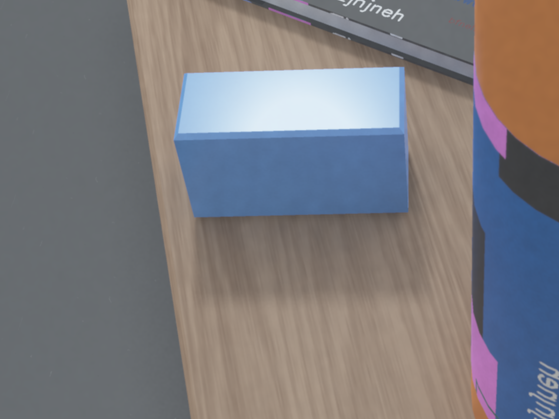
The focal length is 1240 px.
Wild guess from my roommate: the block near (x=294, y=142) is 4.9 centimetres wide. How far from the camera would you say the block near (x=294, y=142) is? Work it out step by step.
Real size ≈ 4.2 cm
Endpoints: (288, 70), (293, 214)
Apparent size = √((293 - 288)² + (214 - 70)²) = 144 px
Distance = focal length × real size / apparent size = 1240 × 4.2 / 144 = 36.2 cm
